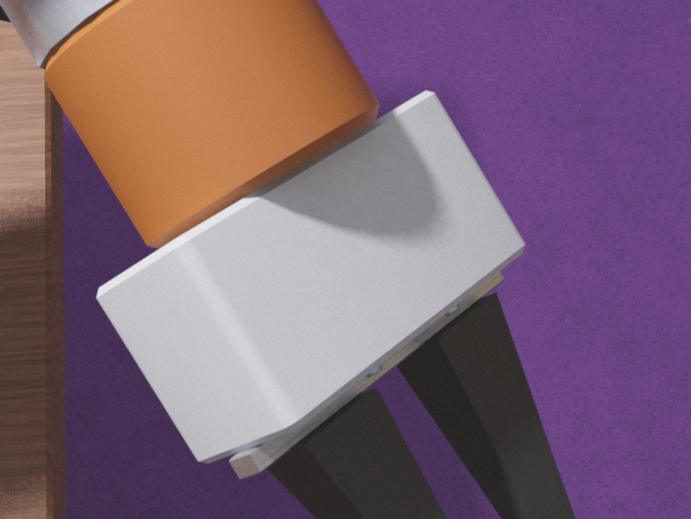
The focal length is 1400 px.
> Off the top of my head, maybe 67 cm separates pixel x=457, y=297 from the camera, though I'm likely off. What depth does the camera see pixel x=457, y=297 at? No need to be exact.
about 37 cm
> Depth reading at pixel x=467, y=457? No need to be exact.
about 39 cm
